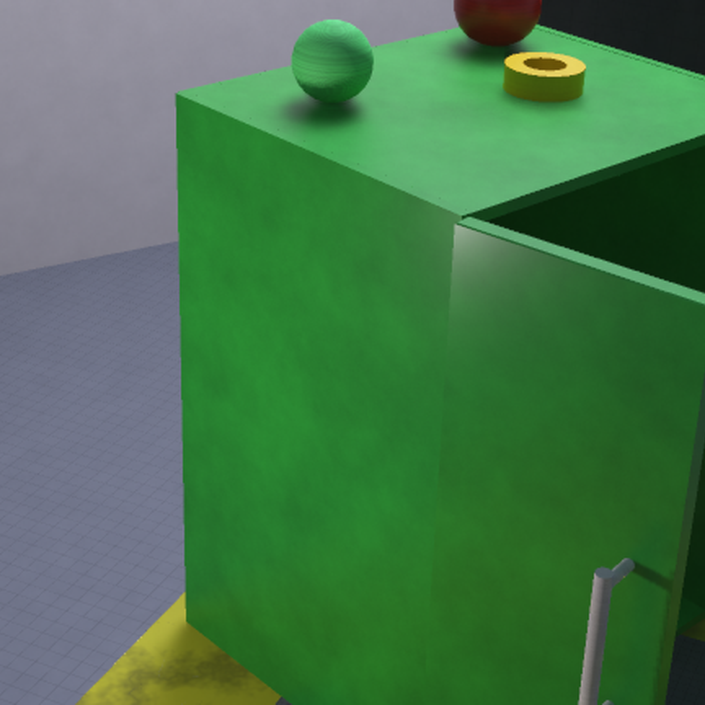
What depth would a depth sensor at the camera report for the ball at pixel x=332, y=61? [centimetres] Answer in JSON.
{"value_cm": 104.7}
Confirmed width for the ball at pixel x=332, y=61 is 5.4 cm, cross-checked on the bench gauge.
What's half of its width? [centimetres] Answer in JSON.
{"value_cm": 2.7}
